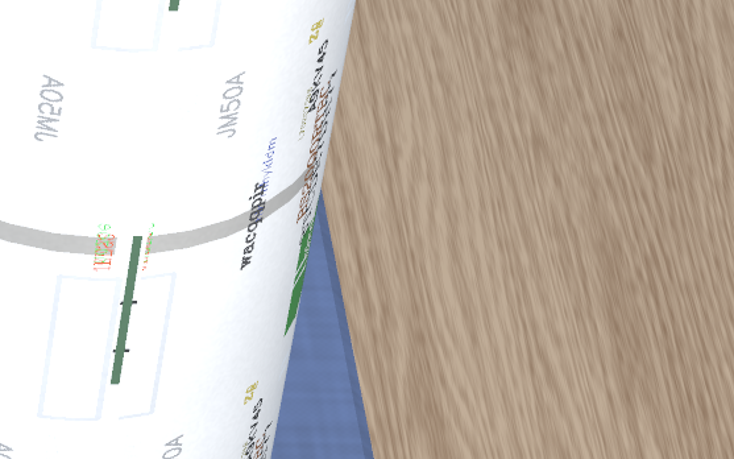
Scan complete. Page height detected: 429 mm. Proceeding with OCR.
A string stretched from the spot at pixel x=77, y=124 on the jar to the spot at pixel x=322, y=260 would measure 154 mm.
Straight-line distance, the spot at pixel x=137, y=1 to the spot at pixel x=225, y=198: 38 mm.
